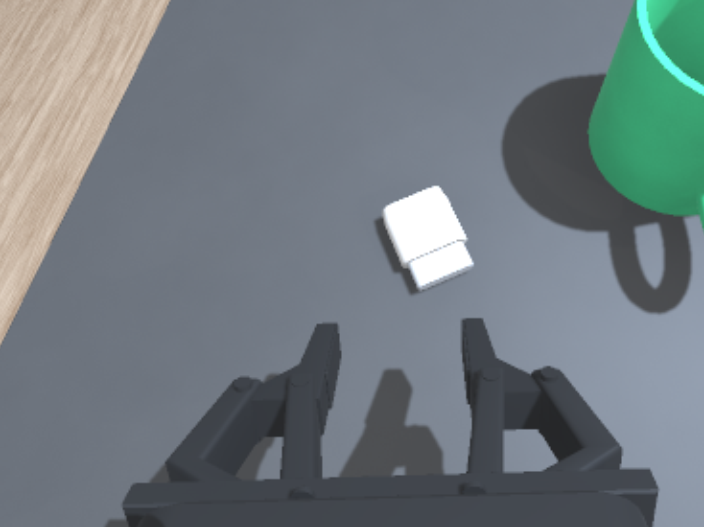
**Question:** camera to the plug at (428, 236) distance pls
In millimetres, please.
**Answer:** 243 millimeters.

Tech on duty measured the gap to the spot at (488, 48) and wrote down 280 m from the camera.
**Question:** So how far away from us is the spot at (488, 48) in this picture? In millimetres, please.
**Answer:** It looks closer to 280 millimeters, so I'd double-check that 280 m.

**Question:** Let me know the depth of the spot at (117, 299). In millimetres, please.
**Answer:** 273 millimeters.

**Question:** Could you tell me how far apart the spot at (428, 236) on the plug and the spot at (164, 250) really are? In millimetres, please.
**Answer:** 118 millimeters.

